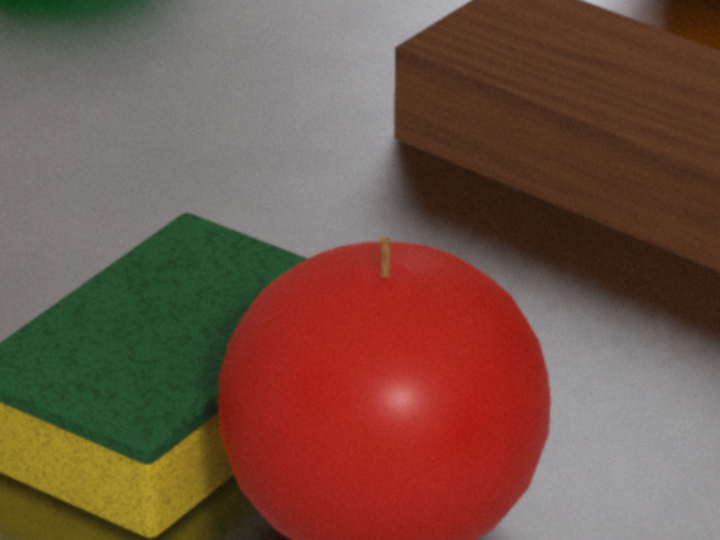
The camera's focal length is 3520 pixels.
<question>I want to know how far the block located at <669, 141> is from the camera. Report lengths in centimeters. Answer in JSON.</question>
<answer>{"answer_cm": 101.2}</answer>
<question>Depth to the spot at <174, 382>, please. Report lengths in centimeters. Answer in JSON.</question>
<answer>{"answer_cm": 91.3}</answer>
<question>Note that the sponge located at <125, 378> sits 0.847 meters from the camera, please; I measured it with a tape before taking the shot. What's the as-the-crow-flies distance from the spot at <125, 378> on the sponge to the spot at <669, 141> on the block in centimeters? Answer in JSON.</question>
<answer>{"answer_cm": 17.7}</answer>
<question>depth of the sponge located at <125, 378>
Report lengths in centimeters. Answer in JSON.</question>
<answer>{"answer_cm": 84.7}</answer>
